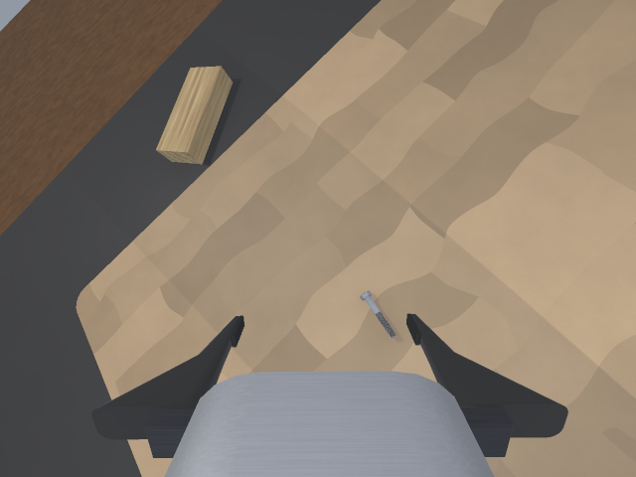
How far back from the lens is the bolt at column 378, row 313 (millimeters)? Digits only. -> 222
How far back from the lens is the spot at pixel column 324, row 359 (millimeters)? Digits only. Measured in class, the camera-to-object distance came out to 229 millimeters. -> 229
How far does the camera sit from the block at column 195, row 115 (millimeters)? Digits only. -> 319
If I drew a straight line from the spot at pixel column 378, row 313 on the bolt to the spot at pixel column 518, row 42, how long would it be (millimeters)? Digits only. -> 258
